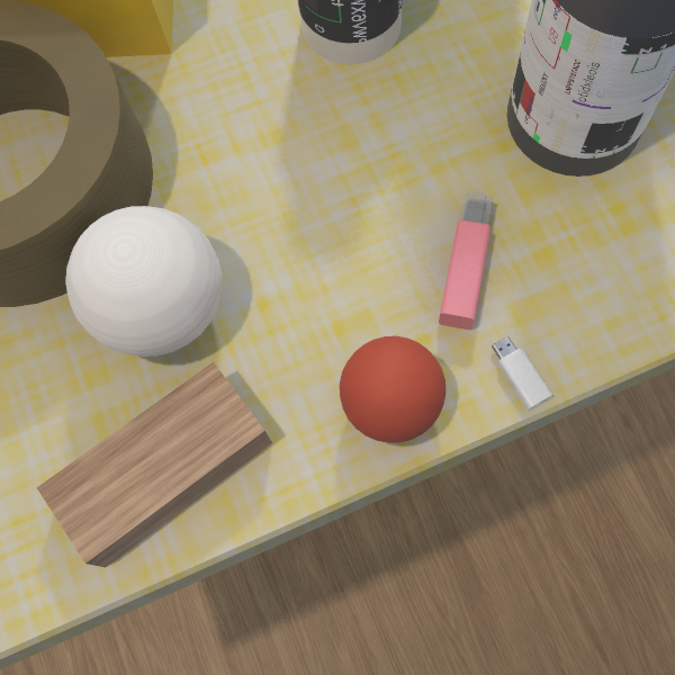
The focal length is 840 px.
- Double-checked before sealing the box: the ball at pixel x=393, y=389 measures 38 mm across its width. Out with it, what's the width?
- 38 mm
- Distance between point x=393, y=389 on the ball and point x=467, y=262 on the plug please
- 71 mm
